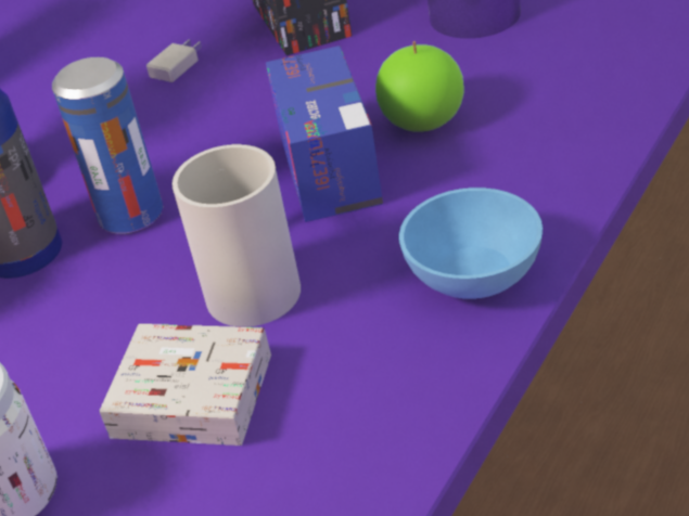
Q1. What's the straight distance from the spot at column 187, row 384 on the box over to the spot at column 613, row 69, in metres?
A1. 0.48m

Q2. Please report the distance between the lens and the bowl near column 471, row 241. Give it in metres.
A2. 0.87m

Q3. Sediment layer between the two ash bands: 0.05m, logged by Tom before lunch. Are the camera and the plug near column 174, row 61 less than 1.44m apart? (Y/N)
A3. Y

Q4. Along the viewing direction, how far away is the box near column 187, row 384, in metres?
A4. 0.77m

